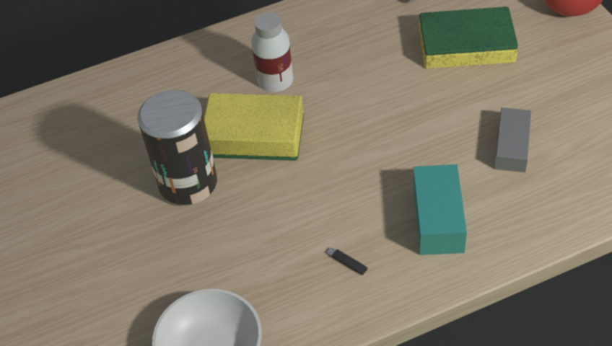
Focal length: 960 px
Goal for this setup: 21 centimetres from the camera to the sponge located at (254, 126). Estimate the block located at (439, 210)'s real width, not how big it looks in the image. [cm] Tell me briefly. That'd be about 4.8 centimetres.
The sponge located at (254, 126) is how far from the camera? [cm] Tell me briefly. Close to 107.1 centimetres.
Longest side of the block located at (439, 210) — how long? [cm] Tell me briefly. About 9.5 centimetres, I think.
